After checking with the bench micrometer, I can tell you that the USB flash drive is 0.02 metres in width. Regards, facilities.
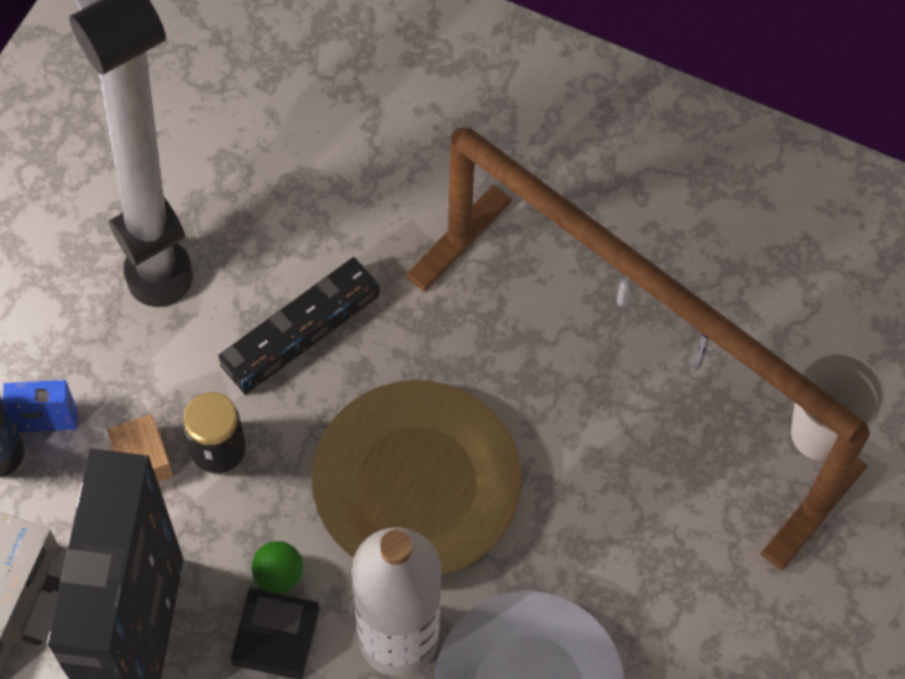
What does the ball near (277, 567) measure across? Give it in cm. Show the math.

Distance ~ 216.3 cm
Edge pixels: (259, 549), (295, 585)
Size in pixels = sqrt((295 - 259)**2 + (585 - 549)**2) = 51 px
Focal length ~ 2010 px
Physical size = distance * size in pixels / focal length = 216.3 * 51 / 2010 = 5.5 cm
